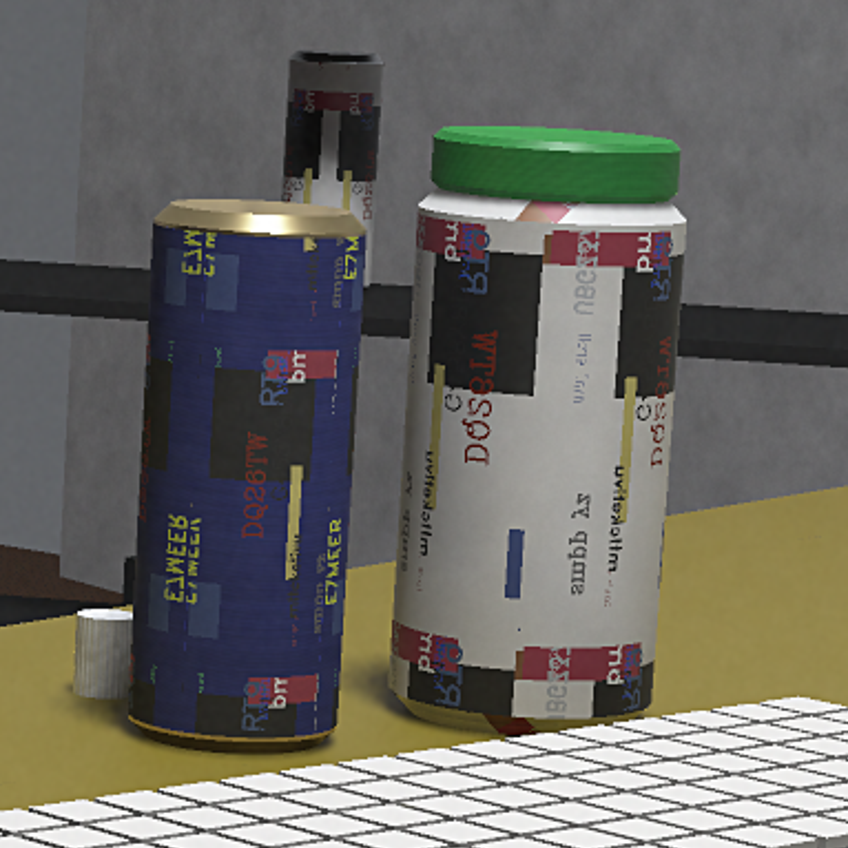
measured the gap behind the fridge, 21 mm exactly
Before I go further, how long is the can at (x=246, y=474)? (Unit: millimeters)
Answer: Somewhere around 135 mm.
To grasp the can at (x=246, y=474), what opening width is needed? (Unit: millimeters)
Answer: Close to 52 mm.
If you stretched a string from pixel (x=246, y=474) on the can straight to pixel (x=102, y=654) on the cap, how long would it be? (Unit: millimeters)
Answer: Somewhere around 97 mm.
